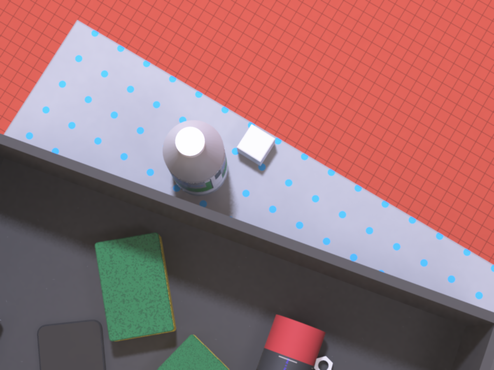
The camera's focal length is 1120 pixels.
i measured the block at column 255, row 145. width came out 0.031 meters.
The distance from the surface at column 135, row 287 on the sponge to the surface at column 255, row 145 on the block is 0.193 meters.
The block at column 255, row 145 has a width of 0.031 meters.
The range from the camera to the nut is 1.158 meters.
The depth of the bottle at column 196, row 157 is 1.057 meters.
